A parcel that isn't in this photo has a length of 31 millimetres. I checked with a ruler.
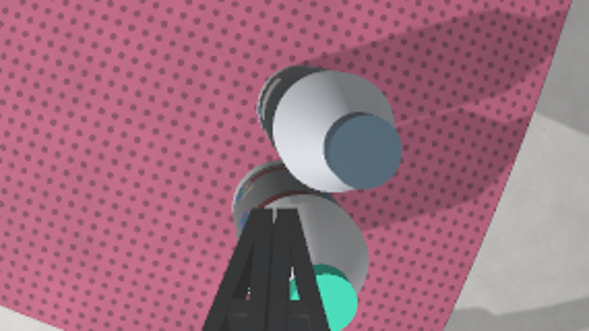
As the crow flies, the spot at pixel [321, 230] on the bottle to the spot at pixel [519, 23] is 250 millimetres.
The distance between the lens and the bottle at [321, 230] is 299 millimetres.
